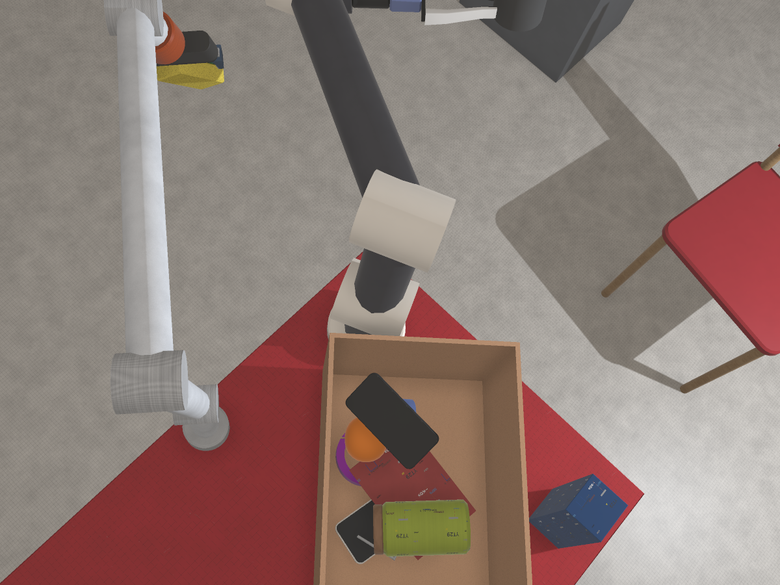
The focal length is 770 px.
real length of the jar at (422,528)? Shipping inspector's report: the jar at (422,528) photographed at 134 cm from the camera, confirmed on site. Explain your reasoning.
Depth = 134.0 cm (given)
Opposite edges: (373, 529), (470, 526)
Apparent size = sqrt((470 - 373)^2 + (529 - 526)^2) = 97 px
Real size = depth * apparent size / focal length = 134.0 * 97 / 770 = 16.9 cm
